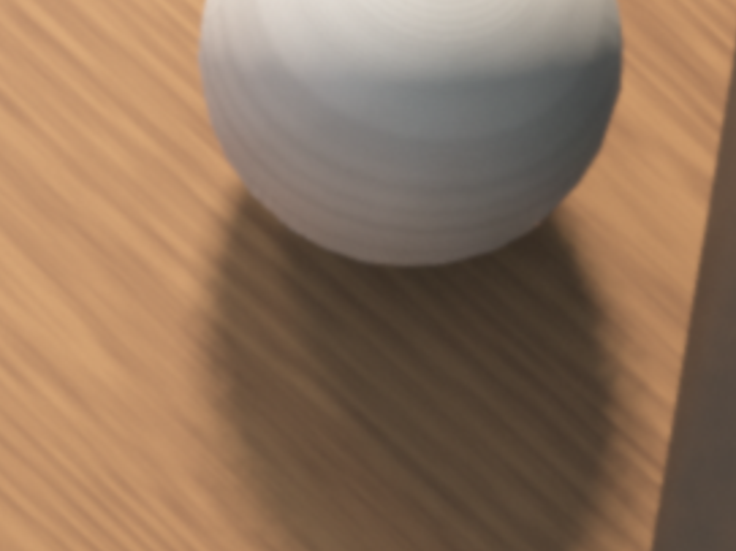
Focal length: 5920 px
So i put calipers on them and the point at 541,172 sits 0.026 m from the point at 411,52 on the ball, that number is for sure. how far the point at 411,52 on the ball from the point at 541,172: 0.026 m
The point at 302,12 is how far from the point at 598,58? 0.04 m
